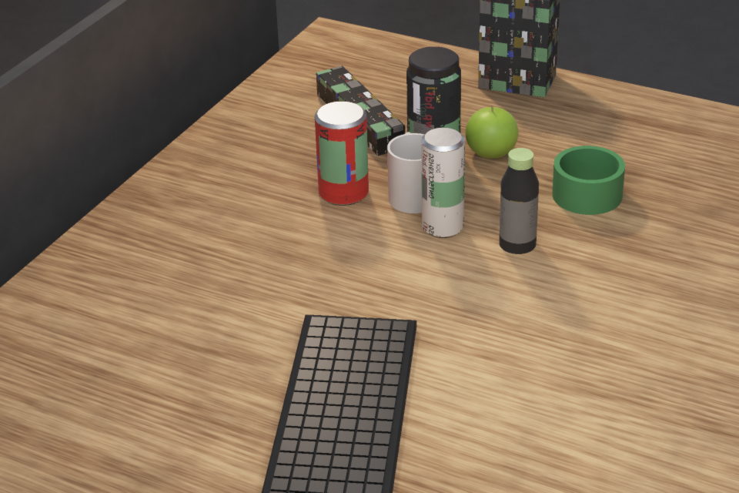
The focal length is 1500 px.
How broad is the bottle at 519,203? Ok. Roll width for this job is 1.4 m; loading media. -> 0.05 m
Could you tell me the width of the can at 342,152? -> 0.06 m
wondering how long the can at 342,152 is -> 0.13 m
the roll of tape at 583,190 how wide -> 0.09 m
